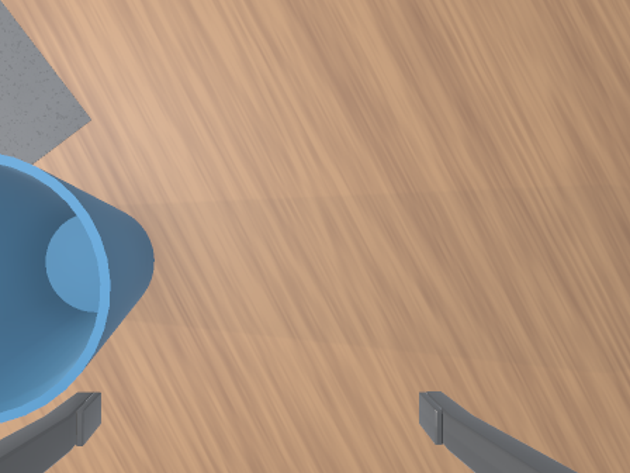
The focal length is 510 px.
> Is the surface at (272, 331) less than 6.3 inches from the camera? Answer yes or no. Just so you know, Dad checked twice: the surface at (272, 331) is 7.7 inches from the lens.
No.
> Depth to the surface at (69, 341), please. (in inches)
6.1 inches.
